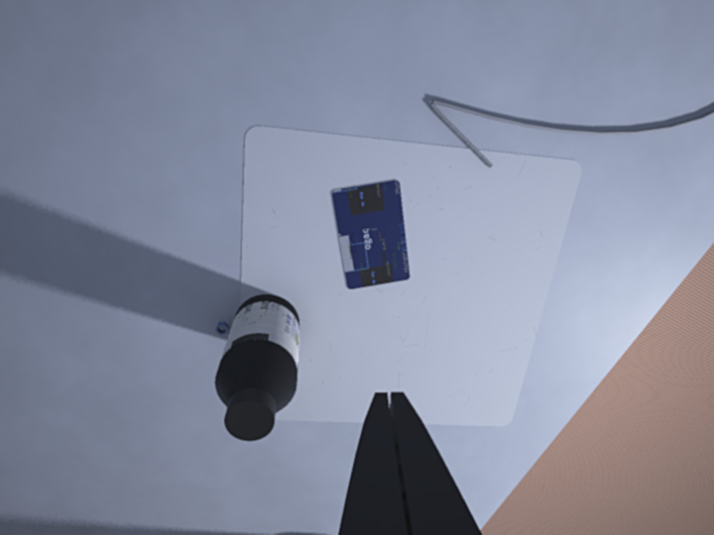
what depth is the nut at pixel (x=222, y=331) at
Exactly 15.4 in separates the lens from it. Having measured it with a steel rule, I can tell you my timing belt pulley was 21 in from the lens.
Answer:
15.4 in
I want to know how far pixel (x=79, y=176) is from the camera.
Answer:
around 13.3 in
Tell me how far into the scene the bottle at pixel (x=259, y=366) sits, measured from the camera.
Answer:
around 11.7 in
